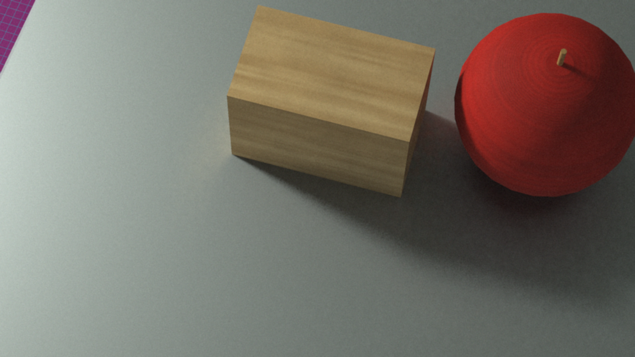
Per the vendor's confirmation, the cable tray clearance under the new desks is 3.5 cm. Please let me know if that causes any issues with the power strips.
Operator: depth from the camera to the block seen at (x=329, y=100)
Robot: 64.8 cm.
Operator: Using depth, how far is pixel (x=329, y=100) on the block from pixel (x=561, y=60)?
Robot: Just about 9.9 cm.
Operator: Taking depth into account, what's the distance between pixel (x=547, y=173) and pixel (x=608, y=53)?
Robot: Straight line: 5.7 cm.
